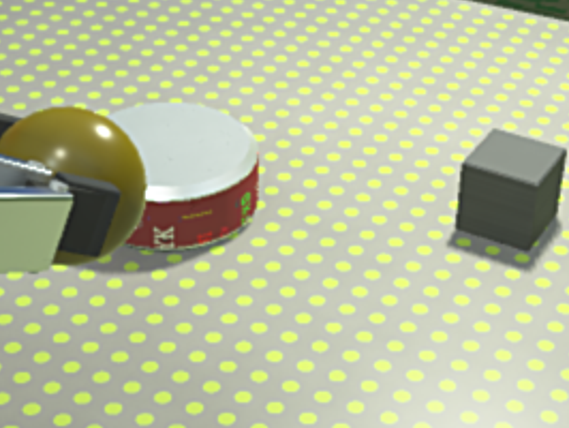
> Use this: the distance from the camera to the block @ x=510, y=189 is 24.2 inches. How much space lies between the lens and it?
24.2 inches
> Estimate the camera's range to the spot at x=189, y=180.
24 inches
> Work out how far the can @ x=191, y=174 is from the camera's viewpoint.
24.2 inches
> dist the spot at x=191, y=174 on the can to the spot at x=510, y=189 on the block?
5.7 inches
